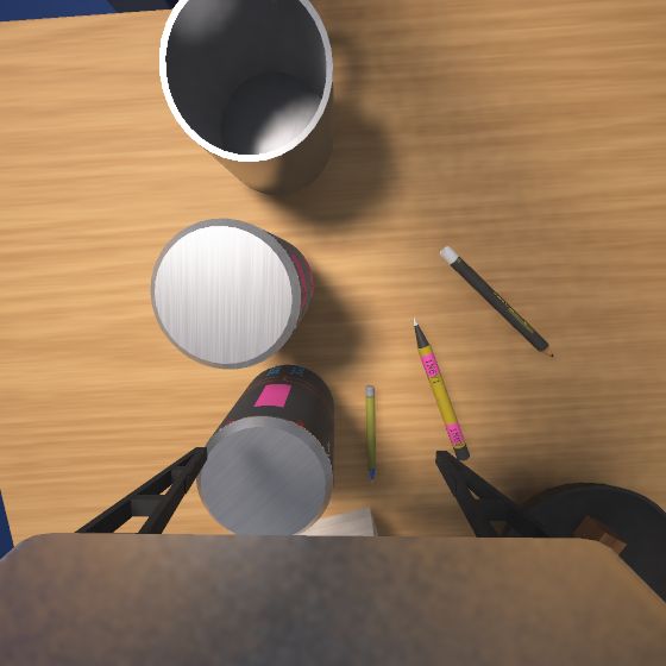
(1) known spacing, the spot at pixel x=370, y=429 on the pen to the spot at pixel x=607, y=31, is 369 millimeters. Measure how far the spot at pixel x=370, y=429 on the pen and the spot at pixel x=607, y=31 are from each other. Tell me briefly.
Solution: Based on your figure, 369 millimeters.
